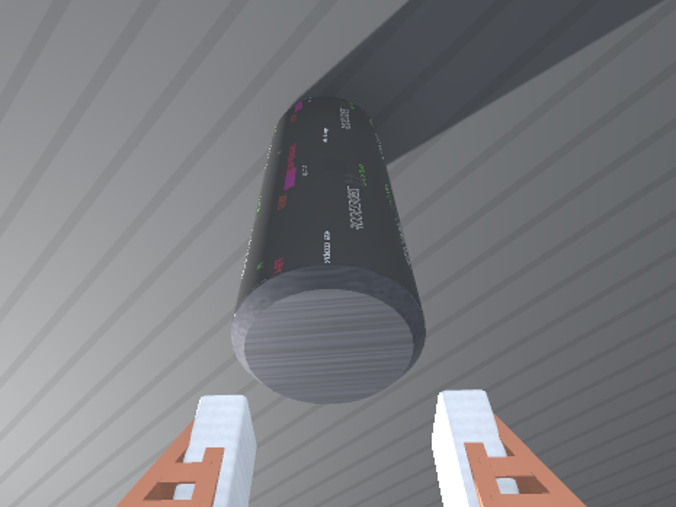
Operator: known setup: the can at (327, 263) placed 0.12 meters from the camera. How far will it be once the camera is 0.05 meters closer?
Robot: That would be 0.07 meters.
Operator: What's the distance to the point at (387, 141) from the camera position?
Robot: The point at (387, 141) sits 0.246 meters from the camera.
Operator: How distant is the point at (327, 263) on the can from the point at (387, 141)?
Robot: The direct distance between the point at (327, 263) on the can and the point at (387, 141) works out to 0.144 meters.
